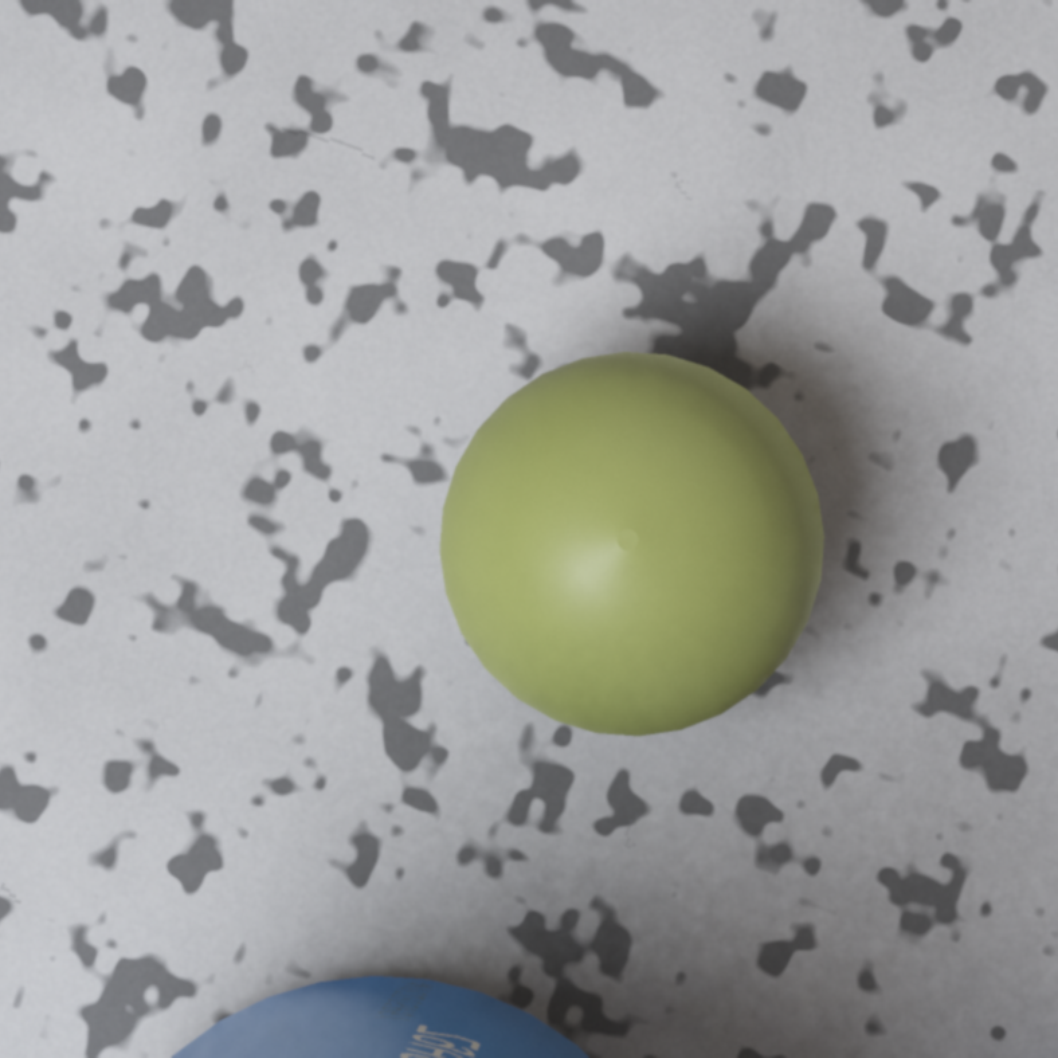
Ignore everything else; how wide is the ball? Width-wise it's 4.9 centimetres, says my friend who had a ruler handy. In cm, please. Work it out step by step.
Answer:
Actual size = 4.9 cm (from the question)
Answer: 4.9 cm
